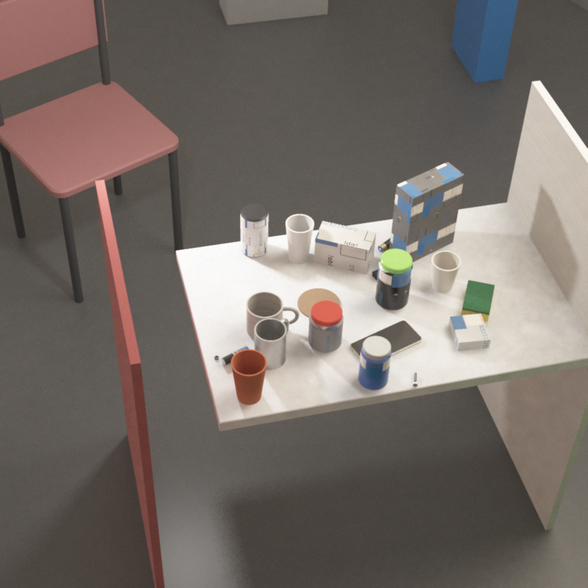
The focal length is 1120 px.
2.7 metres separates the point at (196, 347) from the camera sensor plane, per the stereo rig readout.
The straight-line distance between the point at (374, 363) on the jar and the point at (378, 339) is 0.04 metres.
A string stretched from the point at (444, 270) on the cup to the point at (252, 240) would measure 0.36 metres.
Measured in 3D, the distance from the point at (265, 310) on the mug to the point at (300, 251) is 0.15 metres.
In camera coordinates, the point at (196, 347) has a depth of 2.7 metres.
